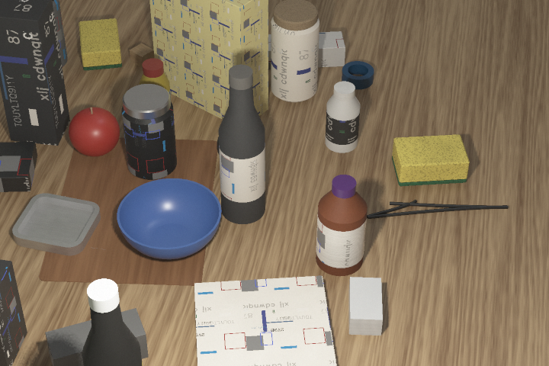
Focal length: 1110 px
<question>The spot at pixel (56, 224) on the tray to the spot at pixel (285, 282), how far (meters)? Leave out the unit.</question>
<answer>0.33</answer>
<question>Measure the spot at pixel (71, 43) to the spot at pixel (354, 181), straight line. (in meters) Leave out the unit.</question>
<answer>0.67</answer>
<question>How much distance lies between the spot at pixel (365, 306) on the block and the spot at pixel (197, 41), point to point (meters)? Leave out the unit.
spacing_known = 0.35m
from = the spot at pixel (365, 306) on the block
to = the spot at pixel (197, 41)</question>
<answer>0.35</answer>
